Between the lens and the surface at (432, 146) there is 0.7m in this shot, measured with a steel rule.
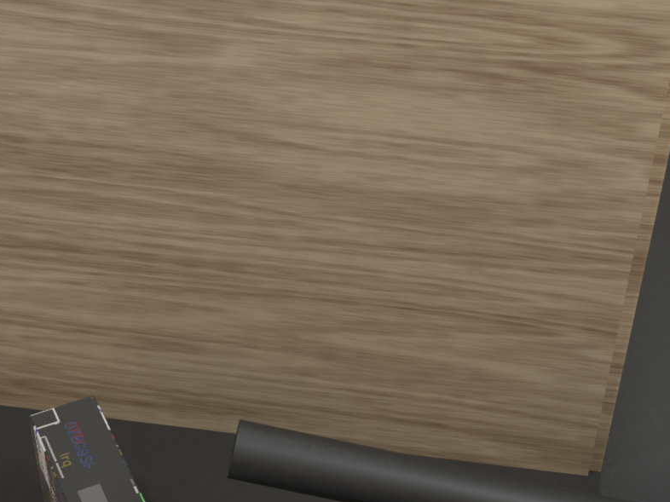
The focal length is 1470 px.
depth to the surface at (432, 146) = 0.7m
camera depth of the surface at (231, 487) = 0.828m
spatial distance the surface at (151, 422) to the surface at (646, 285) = 0.335m
